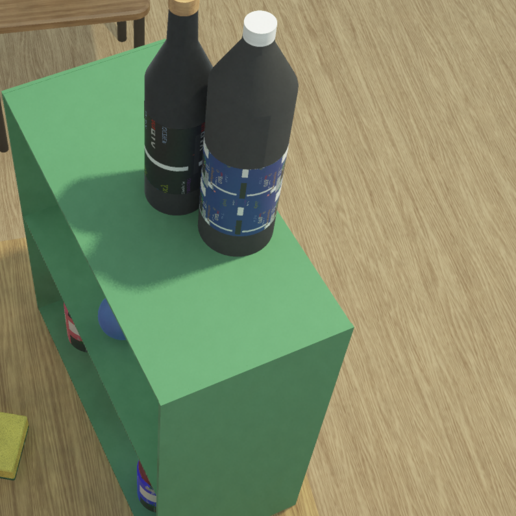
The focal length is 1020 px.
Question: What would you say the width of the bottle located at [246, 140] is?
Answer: 86 mm

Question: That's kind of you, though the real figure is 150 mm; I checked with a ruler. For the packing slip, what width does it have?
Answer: 150 mm

